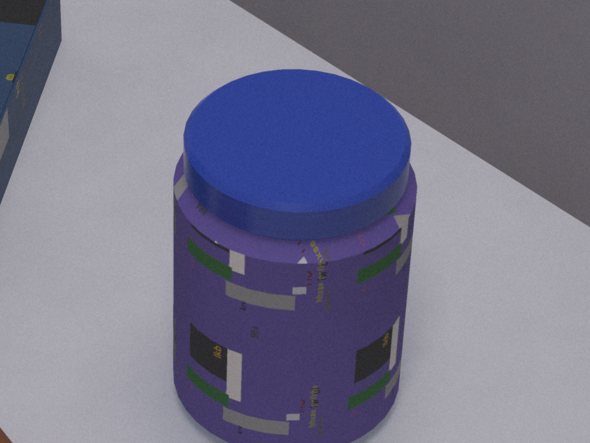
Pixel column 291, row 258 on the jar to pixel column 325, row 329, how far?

approximately 32 mm

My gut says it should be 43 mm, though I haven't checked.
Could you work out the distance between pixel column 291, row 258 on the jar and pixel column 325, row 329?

approximately 32 mm

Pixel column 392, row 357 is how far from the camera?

approximately 748 mm

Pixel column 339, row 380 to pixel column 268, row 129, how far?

approximately 86 mm

